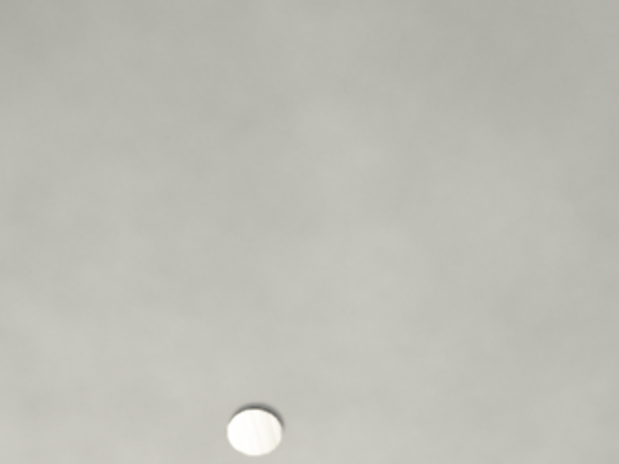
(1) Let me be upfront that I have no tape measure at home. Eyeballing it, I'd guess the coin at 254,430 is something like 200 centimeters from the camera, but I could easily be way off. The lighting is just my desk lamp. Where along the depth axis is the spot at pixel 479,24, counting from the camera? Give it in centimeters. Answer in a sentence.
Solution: The distance from the camera to the spot at pixel 479,24 is 23 centimeters.
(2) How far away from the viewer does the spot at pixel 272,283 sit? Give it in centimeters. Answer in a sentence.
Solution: The camera depth at the spot at pixel 272,283 is 26.6 centimeters.
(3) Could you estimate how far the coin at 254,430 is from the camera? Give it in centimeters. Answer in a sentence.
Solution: Measured from the camera, the coin at 254,430 is 28.7 centimeters away.
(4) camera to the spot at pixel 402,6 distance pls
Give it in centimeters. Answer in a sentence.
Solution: The range from the camera to the spot at pixel 402,6 is 22.8 centimeters.
